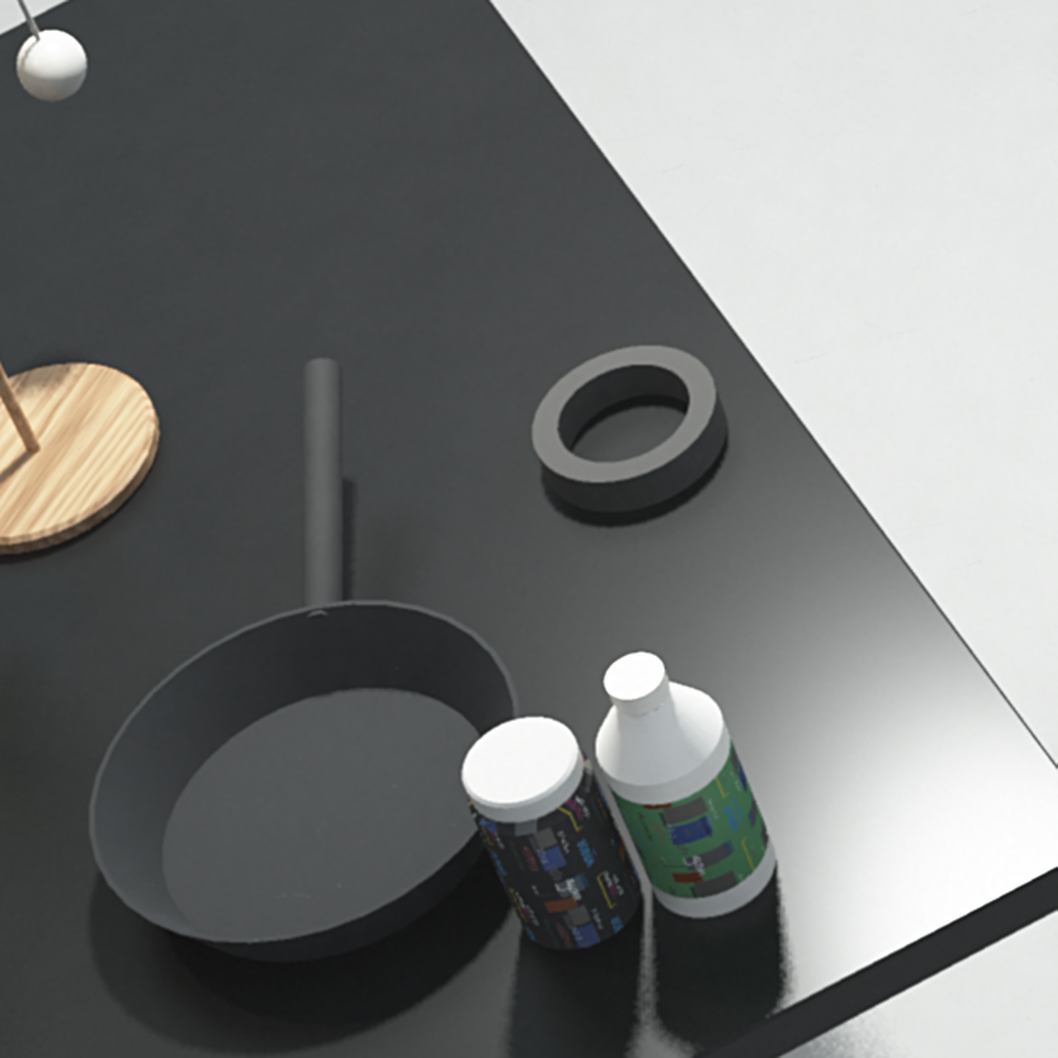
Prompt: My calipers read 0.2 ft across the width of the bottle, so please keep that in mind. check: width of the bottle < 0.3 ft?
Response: yes

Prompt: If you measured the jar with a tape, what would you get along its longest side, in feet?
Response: 0.4

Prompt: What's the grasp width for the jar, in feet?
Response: 0.2

